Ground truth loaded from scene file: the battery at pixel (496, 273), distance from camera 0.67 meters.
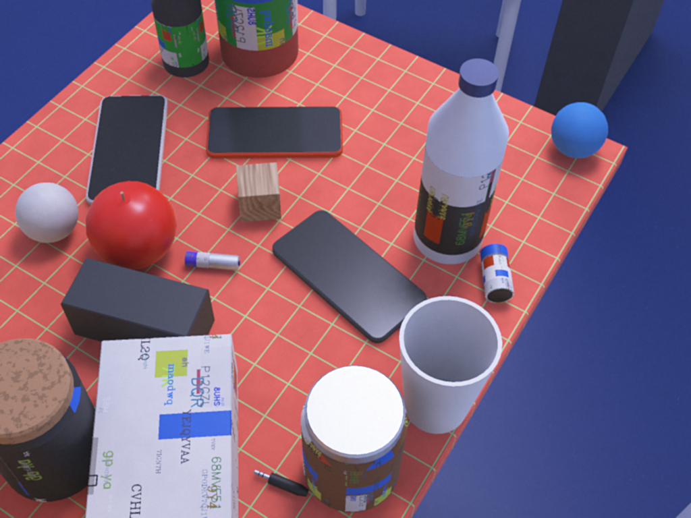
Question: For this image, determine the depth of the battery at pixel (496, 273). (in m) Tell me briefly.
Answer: Along the camera's viewing axis, the battery at pixel (496, 273) is 0.67 meters out.

